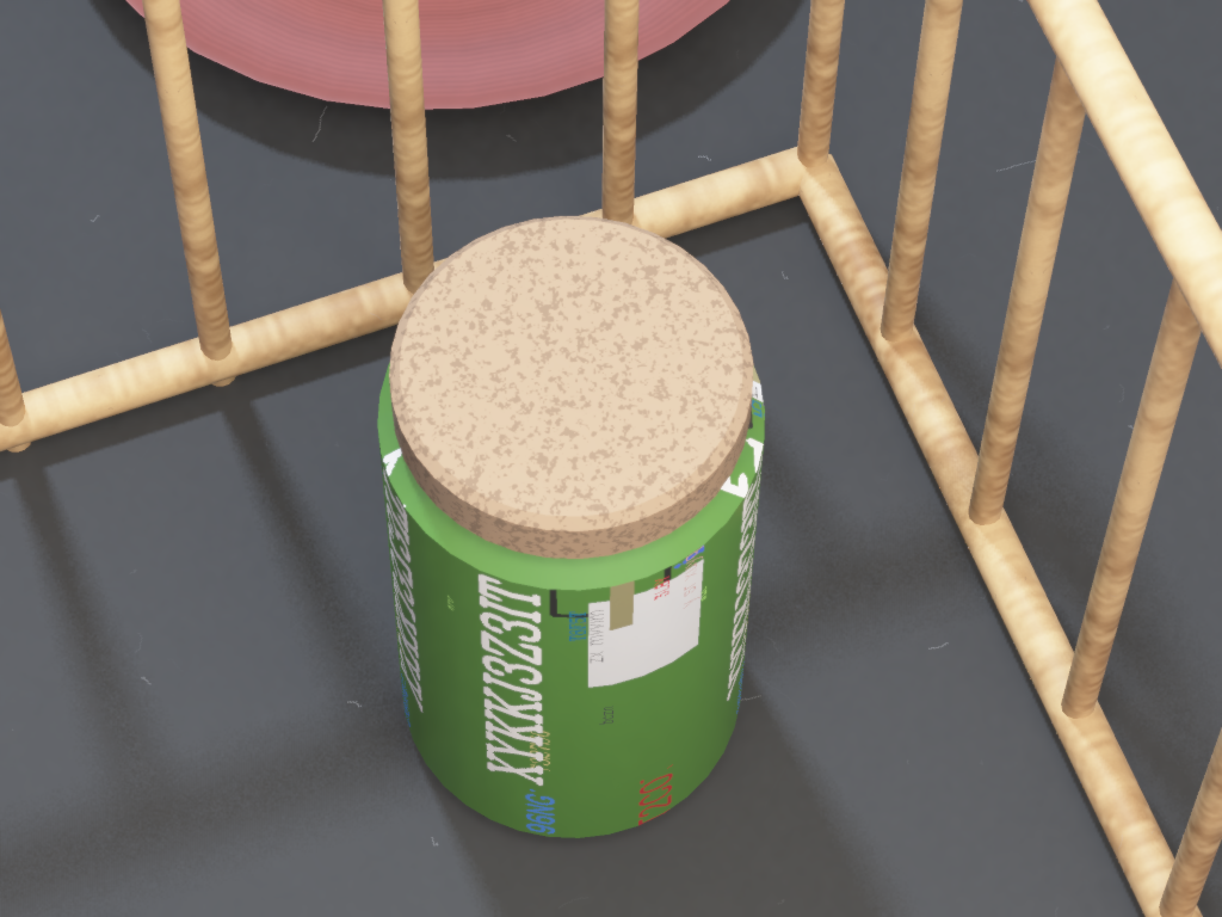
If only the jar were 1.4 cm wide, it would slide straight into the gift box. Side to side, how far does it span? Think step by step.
Distance from the camera ≈ 74.1 cm
Opposite edges: (386, 512), (755, 541)
Apparent size = √((755 − 386)² + (541 − 512)²) = 370 px
Focal length ≈ 3820 px
Physical size = distance from the camera × apparent size ÷ focal length = 74.1 × 370 ÷ 3820 = 7.2 cm
